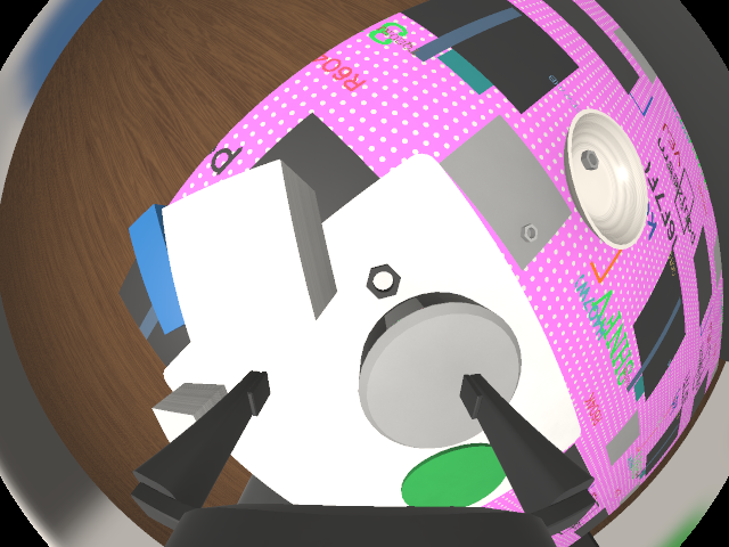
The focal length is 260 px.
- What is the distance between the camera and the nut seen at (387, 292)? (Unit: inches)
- 5.2 in
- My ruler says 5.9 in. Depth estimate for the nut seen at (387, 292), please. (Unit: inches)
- 5.9 in
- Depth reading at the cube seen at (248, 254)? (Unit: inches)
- 3.7 in
